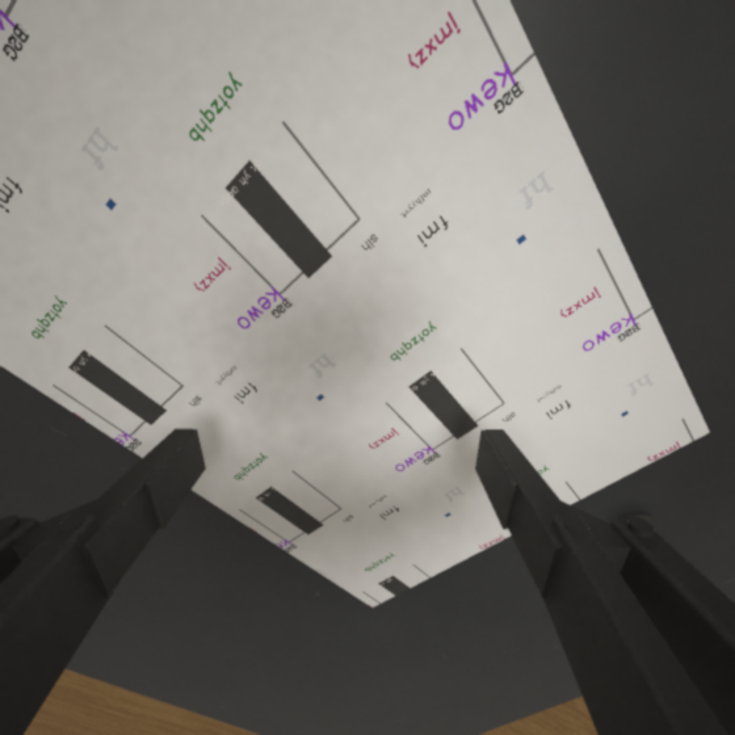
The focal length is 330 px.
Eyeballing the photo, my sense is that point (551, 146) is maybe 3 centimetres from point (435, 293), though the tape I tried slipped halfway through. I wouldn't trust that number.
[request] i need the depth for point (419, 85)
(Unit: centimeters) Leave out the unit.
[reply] 9.5
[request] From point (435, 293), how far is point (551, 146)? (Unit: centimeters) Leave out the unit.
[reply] 5.7
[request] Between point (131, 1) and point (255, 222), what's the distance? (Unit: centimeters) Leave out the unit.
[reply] 5.9
